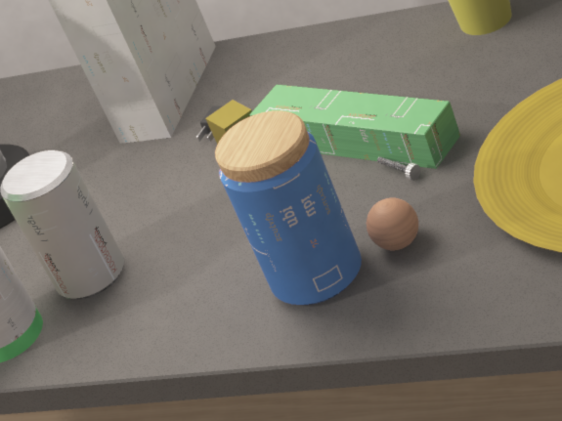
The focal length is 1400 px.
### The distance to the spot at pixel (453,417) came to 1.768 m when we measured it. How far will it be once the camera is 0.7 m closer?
1.068 m

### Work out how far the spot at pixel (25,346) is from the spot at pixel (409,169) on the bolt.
0.324 m

